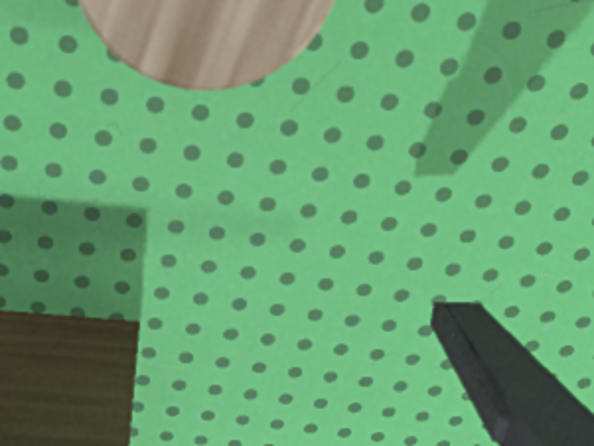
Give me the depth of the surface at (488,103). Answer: Maybe 14.3 cm.
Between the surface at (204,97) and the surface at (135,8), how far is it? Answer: I'd say 4.3 cm.
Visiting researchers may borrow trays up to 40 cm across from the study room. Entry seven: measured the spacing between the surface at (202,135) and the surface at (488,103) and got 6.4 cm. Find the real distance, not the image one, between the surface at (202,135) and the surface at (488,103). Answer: It's 6.4 cm.
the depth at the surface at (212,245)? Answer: 15.2 cm.
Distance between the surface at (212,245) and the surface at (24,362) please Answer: Straight line: 5.2 cm.
